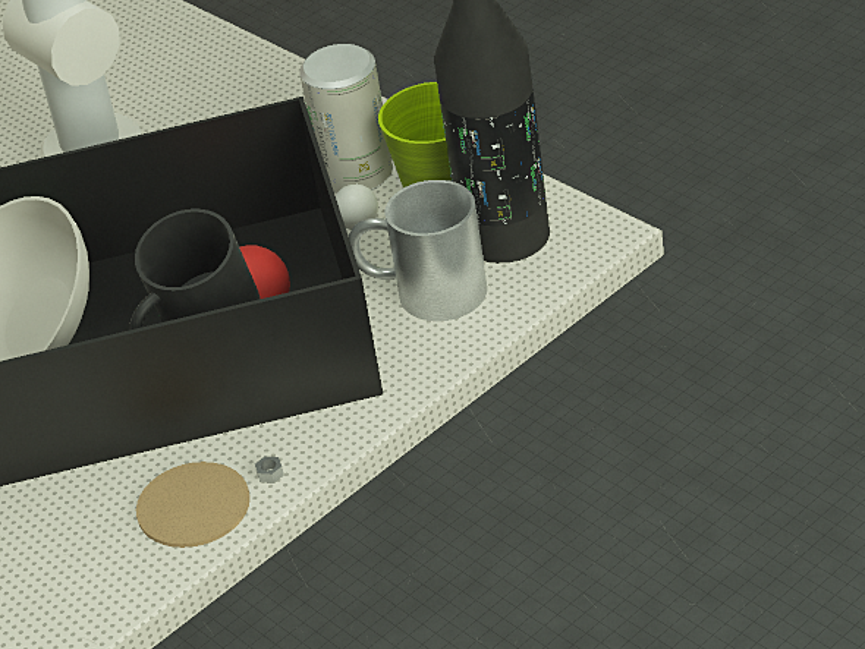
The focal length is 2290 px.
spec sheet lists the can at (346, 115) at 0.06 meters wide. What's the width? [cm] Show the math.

True size = 6.0 cm, as given
No estimate is needed, so the answer is 6.0 cm.
